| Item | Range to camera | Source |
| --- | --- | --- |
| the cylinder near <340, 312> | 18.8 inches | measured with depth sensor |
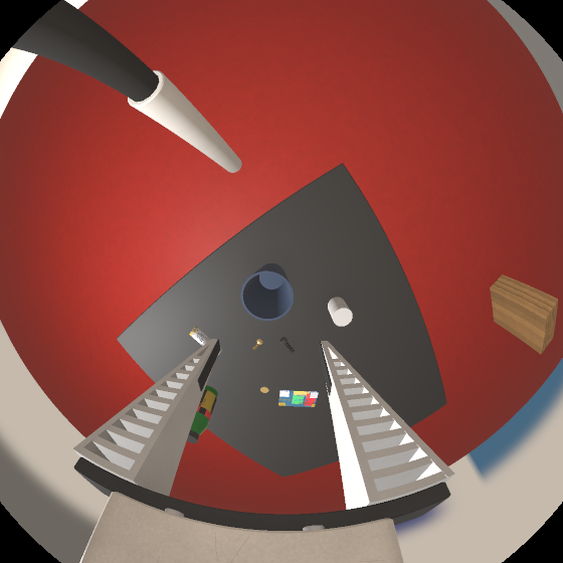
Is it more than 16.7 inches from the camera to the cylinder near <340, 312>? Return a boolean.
True

